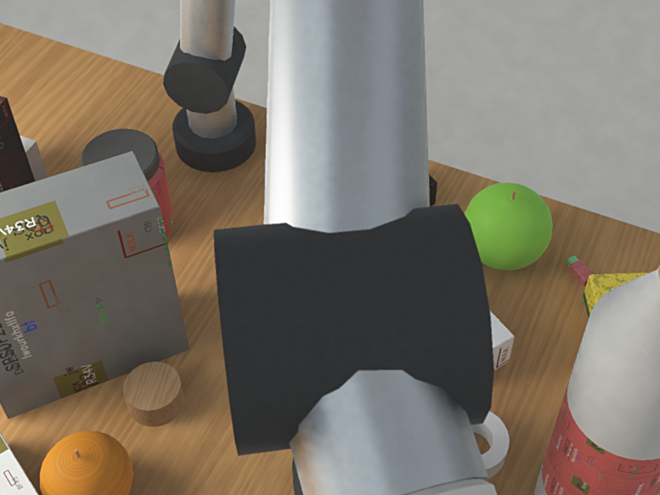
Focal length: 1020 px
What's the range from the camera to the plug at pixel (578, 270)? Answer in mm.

944 mm

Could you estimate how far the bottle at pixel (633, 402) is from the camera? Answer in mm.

614 mm

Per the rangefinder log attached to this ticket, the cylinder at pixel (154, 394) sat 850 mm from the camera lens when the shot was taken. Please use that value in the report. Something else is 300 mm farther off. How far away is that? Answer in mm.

1150 mm

